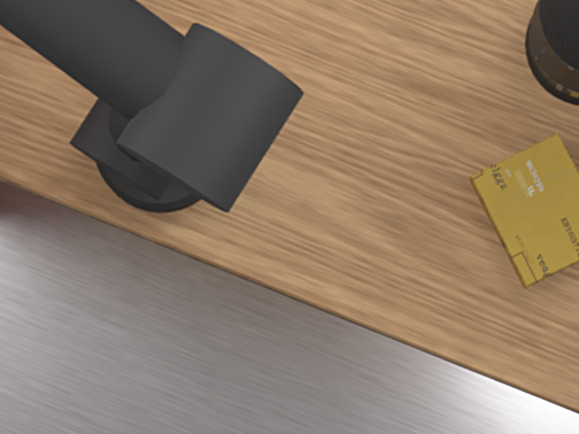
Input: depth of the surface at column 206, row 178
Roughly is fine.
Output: 5 ft.
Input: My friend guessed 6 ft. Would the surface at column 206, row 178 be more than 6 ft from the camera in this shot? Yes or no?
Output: No.
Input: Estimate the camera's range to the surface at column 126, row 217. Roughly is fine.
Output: 6 ft.
